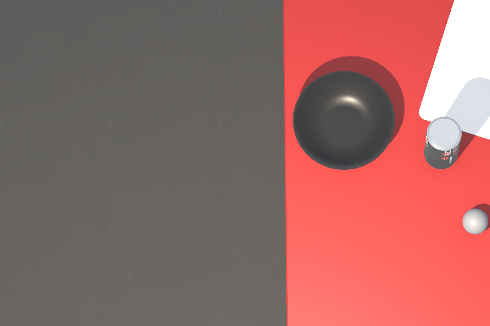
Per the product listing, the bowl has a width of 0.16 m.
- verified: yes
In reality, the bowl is 0.16 m wide.
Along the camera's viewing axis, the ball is 3.58 m out.
